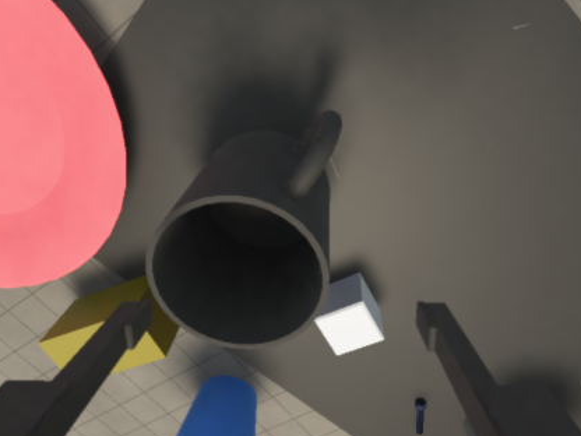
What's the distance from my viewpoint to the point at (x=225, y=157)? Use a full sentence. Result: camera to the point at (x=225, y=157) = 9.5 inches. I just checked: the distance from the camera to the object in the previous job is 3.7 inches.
Along the camera's viewing axis, the point at (x=225, y=157) is 9.5 inches out.

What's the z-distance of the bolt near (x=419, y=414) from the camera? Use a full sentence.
Seen from the camera, the bolt near (x=419, y=414) lies at a depth of 14.8 inches.

